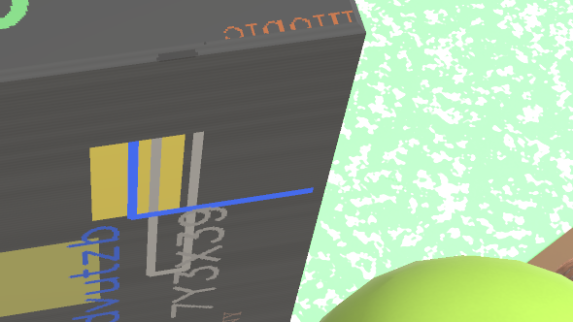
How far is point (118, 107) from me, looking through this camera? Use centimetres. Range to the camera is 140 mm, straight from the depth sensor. 14 centimeters, going by the figure you gave.
